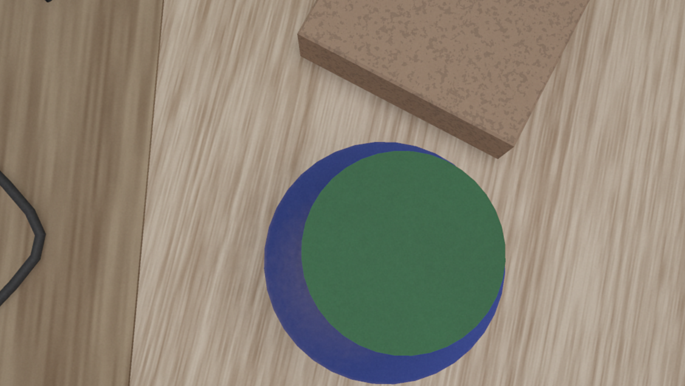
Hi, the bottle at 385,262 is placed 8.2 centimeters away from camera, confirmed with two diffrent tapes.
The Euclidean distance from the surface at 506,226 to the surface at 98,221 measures 11 centimeters.
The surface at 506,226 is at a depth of 18.3 centimeters.
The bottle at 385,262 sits 8.2 centimeters from the camera.
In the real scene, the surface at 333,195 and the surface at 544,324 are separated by 11.7 centimeters, point to point.
